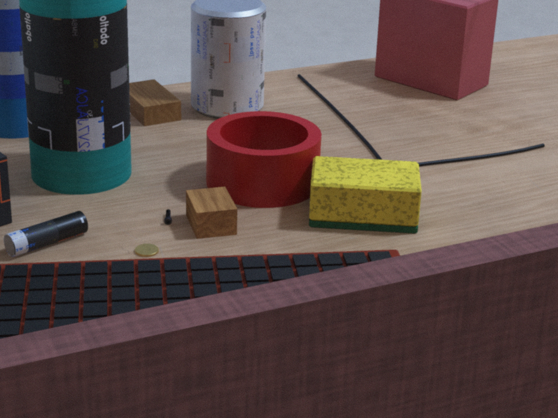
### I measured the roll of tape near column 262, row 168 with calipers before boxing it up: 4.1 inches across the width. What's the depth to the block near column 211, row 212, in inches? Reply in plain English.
The range from the camera to the block near column 211, row 212 is 39.5 inches.

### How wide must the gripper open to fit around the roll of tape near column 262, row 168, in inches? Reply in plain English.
The roll of tape near column 262, row 168 has a width of 4.1 inches.

